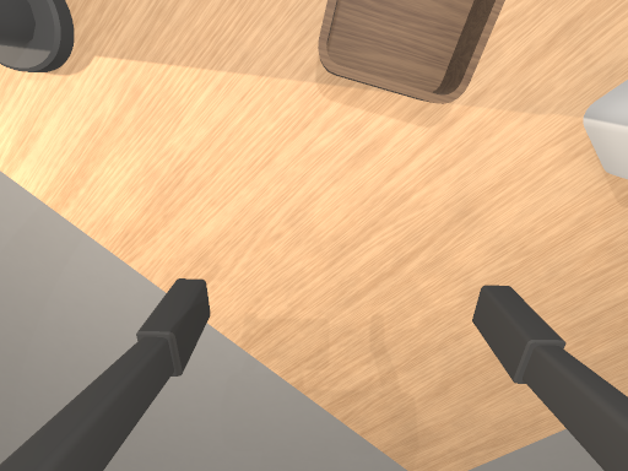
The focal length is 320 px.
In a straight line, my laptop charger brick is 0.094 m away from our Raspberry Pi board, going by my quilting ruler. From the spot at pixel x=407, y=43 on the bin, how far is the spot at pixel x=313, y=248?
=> 0.23 m
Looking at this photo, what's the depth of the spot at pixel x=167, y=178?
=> 0.354 m
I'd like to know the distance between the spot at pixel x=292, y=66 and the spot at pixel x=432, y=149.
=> 0.162 m
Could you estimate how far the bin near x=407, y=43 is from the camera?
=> 0.288 m
